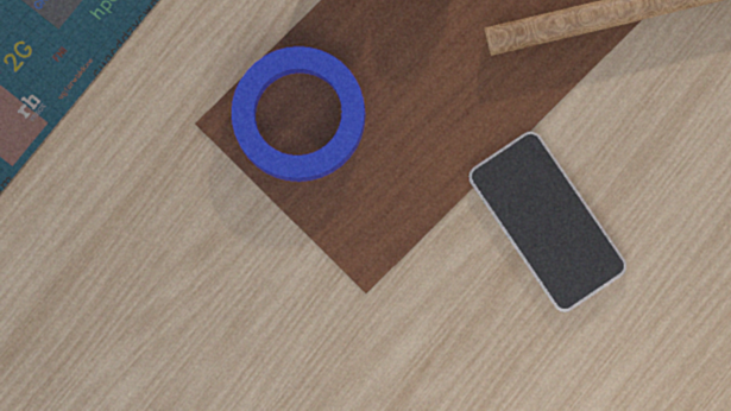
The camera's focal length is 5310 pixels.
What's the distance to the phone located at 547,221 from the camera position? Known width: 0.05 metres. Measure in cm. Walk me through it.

Actual size ≈ 5.0 cm (given)
Opposite edges: (514, 244), (581, 198)
Size in the image = √((581 − 514)² + (244 − 198)²) = 81 px
Depth = focal length × actual size / size in the image = 5310 × 5.0 / 81 = 327.8 cm
